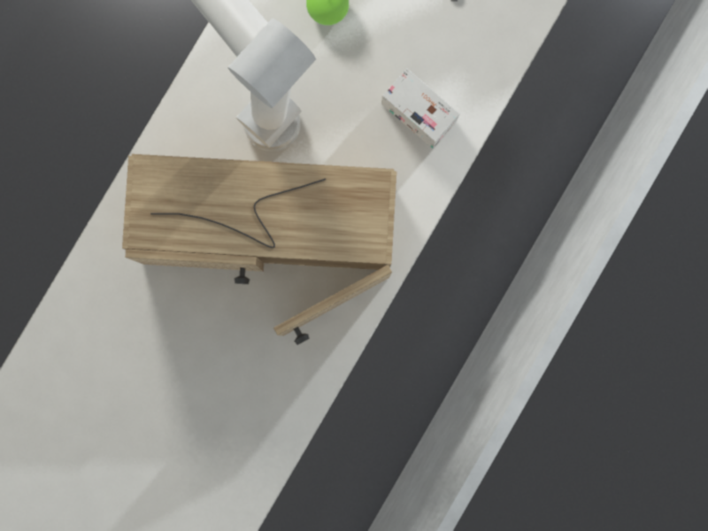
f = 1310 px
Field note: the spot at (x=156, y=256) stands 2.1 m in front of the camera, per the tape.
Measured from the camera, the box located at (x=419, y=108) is 2.2 m away.
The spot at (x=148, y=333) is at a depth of 2.3 m.
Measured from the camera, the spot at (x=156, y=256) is 2.1 m away.
